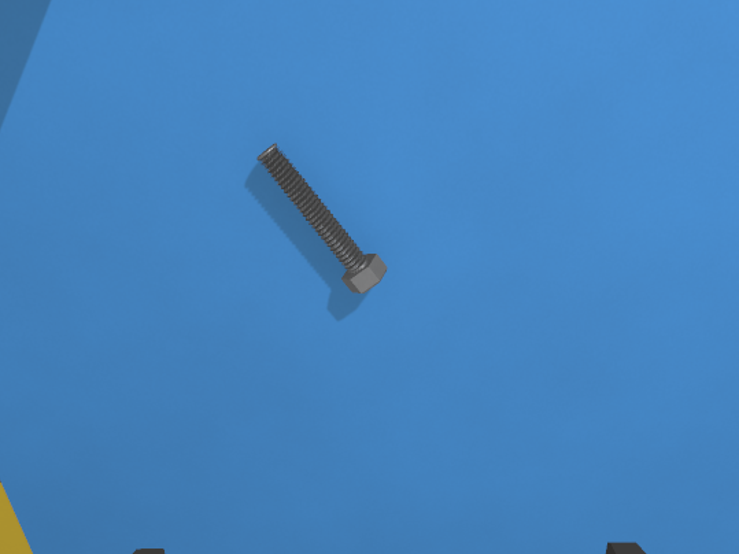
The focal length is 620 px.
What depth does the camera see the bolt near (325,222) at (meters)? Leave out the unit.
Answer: 0.143
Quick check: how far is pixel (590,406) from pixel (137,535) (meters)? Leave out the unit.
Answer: 0.138
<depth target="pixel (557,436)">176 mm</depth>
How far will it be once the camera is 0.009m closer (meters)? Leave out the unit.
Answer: 0.167
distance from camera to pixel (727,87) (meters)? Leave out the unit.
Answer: 0.144
